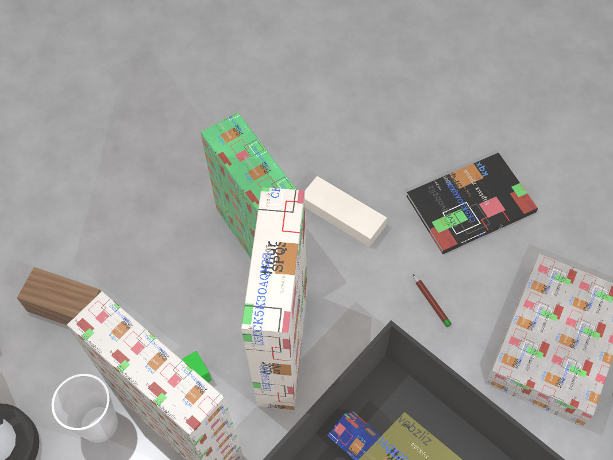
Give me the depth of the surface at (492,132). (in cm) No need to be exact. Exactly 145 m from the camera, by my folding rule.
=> That 145 m doesn't fit this picture. I'd estimate 145 centimetres.
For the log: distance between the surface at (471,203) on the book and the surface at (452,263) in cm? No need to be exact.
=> 11 centimetres.
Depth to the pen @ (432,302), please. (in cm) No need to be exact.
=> 129 centimetres.
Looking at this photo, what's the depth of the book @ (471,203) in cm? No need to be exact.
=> 137 centimetres.
